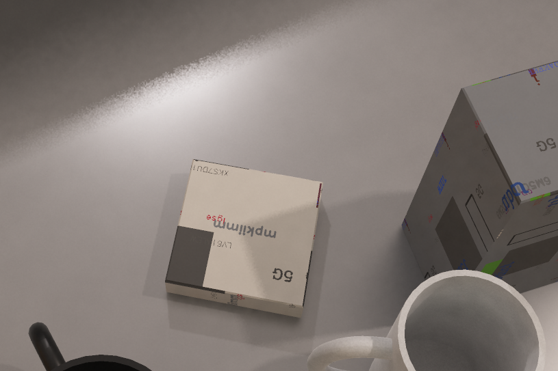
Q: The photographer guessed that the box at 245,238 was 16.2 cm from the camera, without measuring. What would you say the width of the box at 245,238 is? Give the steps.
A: Depth ≈ 57.2 cm
Edge pixels: (177, 226), (312, 250)
Size in the image = √((312 - 177)² + (250 - 226)²) = 137 px
Focal length ≈ 1000 px
Actual size = depth × size in the image / focal length = 57.2 × 137 / 1000 = 7.8 cm
